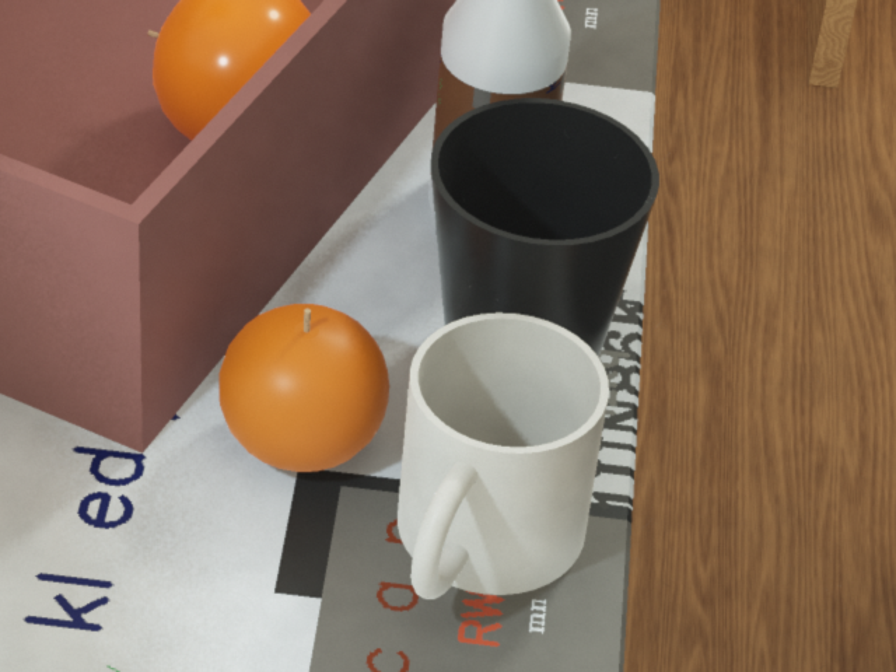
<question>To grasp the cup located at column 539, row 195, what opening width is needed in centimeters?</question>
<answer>8.2 centimeters.</answer>
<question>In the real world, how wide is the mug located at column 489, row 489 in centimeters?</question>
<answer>7.1 centimeters.</answer>
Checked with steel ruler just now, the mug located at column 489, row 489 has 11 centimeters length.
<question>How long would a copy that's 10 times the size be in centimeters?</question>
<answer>110 centimeters.</answer>
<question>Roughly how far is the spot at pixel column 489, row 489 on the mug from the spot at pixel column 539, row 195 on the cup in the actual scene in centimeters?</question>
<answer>17.7 centimeters.</answer>
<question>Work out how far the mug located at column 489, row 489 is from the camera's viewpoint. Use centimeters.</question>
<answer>92.8 centimeters.</answer>
